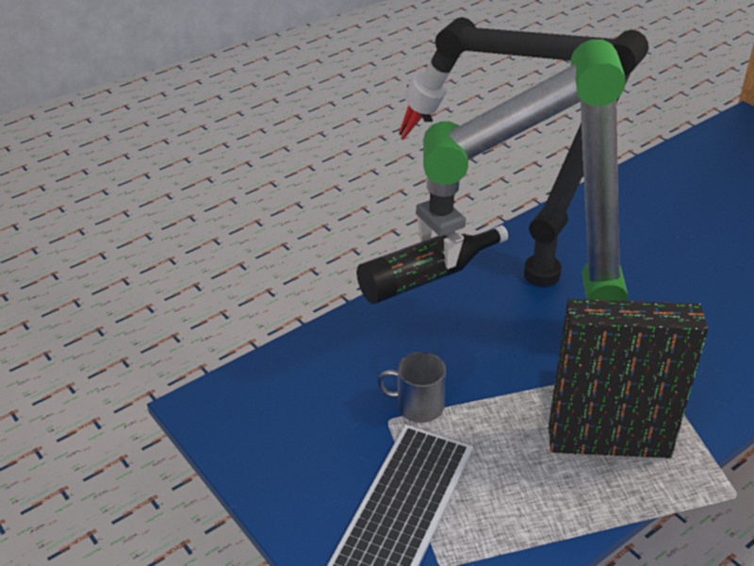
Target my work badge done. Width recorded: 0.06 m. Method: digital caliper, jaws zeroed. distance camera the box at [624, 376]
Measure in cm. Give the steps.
True span ≈ 21.7 cm
Opposite edges: (556, 375), (693, 381)
Apparent span = √((693 − 556)² + (381 − 375)²) = 137 px
Focal length ≈ 970 px
Depth = focal length × true span ÷ apparent span = 970 × 21.7 ÷ 137 = 153.6 cm
